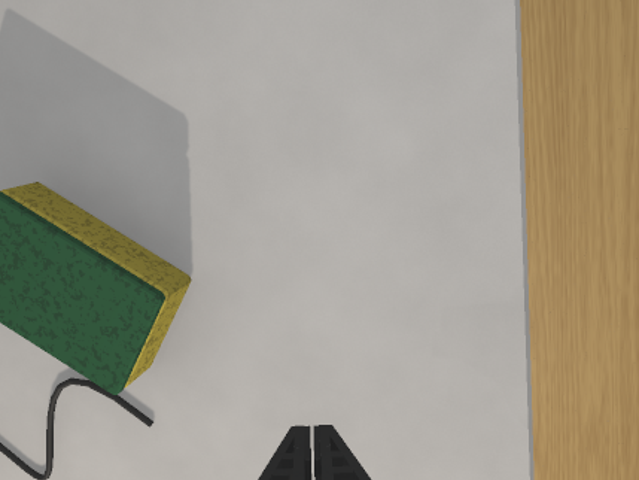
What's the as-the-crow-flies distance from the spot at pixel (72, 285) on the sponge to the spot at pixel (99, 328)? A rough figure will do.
About 0.02 m
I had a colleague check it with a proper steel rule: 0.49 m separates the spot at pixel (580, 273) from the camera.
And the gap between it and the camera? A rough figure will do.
0.49 m
